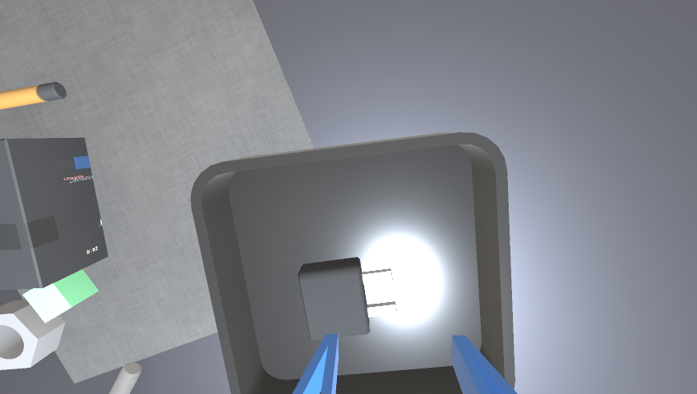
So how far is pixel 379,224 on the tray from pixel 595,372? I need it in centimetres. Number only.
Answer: 18
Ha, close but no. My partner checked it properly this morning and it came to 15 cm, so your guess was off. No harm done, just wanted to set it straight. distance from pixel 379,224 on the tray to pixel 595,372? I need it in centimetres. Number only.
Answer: 15
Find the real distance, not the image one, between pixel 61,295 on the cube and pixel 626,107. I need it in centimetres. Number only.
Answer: 29.6
